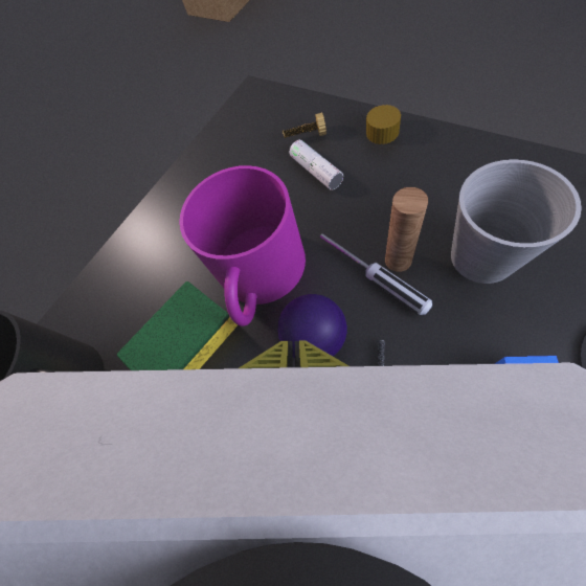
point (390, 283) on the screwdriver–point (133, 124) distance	2060 mm
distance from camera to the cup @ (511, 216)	295 mm
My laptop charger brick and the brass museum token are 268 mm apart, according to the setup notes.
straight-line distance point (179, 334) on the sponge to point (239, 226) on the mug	127 mm
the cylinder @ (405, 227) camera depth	261 mm
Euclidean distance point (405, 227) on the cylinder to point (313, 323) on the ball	101 mm
